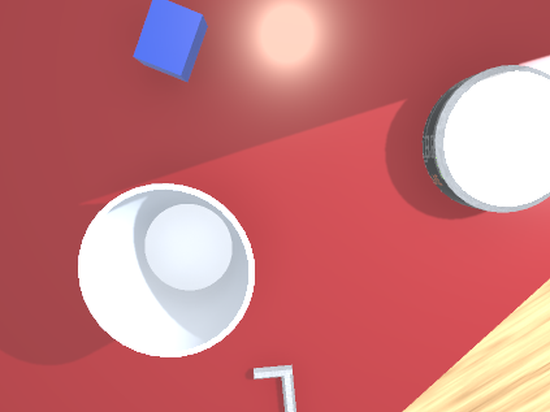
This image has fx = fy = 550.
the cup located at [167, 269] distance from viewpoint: 35.9 cm
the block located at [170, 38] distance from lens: 32.3 cm
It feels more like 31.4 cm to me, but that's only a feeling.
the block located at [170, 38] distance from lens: 32.3 cm
